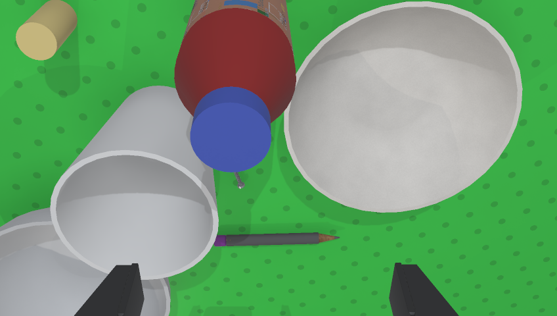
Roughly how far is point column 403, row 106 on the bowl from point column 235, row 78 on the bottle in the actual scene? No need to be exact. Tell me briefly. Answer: Somewhere around 20 cm.
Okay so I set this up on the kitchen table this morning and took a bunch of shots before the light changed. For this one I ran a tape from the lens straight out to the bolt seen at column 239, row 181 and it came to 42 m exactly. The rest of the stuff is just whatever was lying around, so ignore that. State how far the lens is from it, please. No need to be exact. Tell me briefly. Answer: About 42 cm, going by the photo. Is 42 m a typo?
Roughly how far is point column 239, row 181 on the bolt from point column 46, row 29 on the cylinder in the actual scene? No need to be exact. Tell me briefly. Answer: Straight line: 17 cm.
